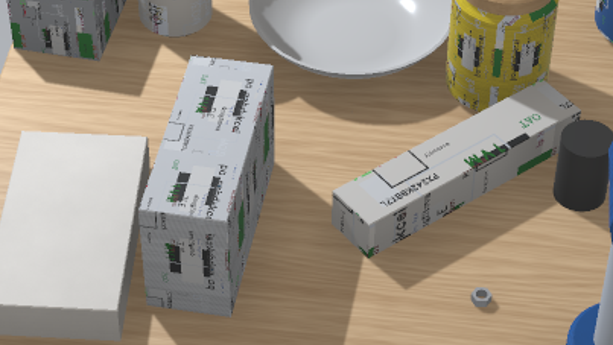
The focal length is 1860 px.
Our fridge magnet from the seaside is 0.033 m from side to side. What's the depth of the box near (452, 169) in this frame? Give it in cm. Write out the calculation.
True span ≈ 5.5 cm
Opposite edges: (438, 134), (473, 199)
Apparent span = √((473 − 438)² + (199 − 134)²) = 74 px
Depth = focal length × true span / apparent span = 1860 × 5.5 / 74 = 138.2 cm
